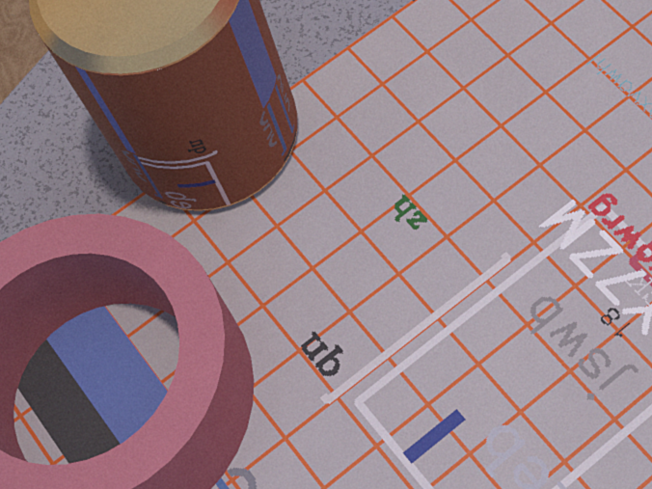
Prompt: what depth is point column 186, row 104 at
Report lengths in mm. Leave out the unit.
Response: 435

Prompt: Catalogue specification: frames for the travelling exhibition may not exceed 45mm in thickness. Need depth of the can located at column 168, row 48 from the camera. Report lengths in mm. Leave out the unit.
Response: 411

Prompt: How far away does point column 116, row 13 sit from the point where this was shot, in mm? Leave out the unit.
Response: 419

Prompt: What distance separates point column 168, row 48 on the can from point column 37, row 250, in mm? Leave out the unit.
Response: 96

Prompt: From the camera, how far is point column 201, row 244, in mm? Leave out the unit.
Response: 504

